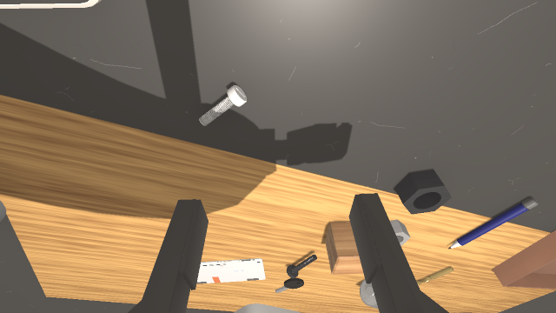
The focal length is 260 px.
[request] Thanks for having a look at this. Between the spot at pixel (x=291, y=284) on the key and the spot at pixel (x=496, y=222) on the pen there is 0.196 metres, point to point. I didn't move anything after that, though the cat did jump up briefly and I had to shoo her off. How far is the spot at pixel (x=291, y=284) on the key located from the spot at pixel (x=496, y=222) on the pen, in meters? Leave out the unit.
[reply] 0.196
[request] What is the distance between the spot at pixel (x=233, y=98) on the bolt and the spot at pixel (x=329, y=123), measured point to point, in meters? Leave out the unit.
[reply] 0.056
